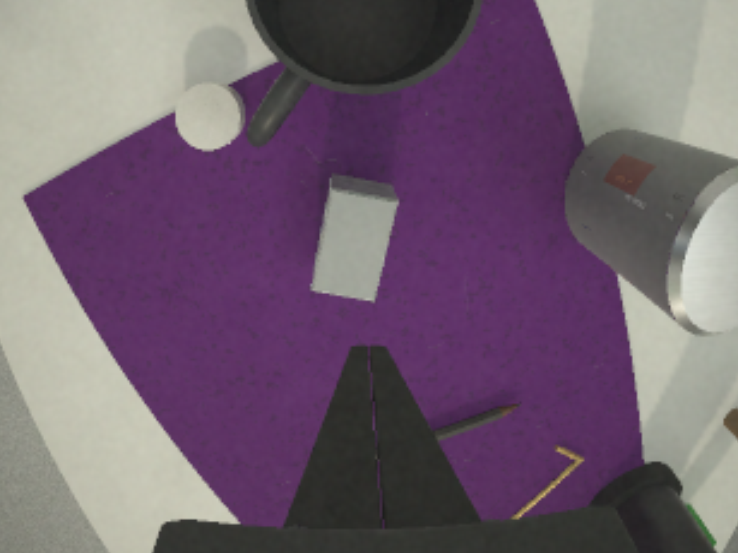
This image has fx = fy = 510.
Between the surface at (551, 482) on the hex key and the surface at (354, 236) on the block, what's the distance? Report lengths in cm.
26.5 centimetres
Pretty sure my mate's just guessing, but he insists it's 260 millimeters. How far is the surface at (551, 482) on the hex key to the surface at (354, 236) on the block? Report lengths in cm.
26.5 centimetres
